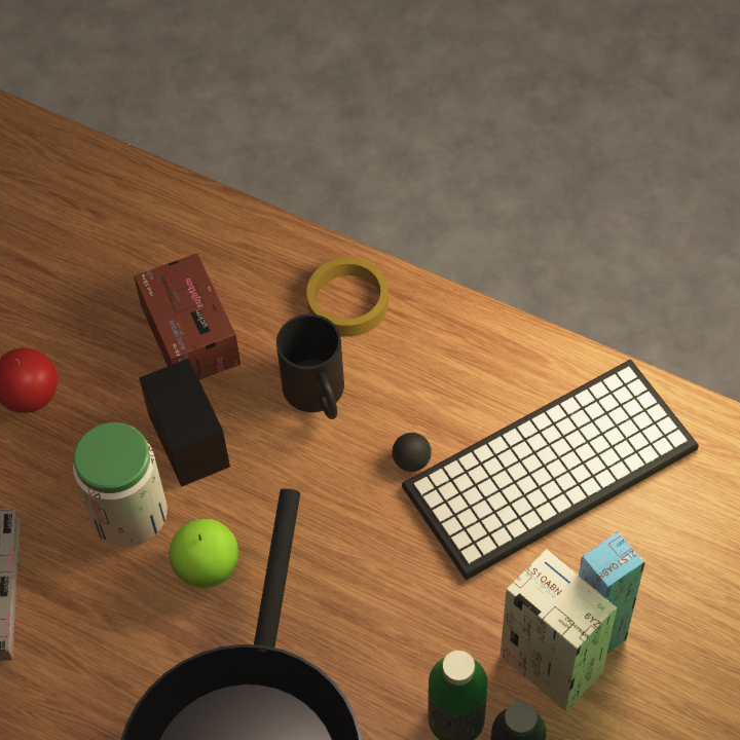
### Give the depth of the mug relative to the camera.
Roughly 2.03 m.

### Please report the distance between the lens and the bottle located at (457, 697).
Roughly 1.72 m.

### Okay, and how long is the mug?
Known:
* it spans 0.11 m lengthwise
0.11 m.

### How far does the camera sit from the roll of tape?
Roughly 2.13 m.

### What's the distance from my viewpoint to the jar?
Roughly 1.84 m.

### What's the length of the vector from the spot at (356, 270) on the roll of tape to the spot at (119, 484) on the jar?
Roughly 0.44 m.

